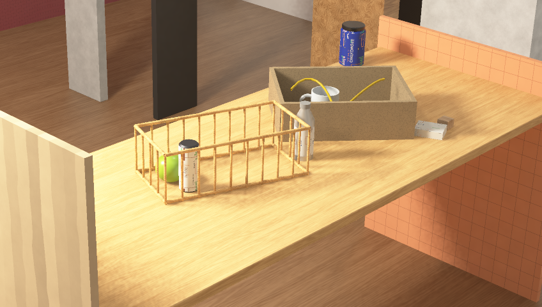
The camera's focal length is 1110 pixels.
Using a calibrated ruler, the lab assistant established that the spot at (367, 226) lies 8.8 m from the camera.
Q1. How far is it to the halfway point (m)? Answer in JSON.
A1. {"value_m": 4.4}

